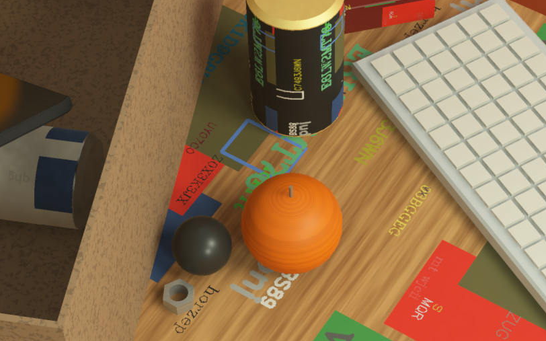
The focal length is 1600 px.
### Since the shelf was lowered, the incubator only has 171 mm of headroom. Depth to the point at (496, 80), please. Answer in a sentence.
The camera sees the point at (496, 80) at a depth of 1140 mm.

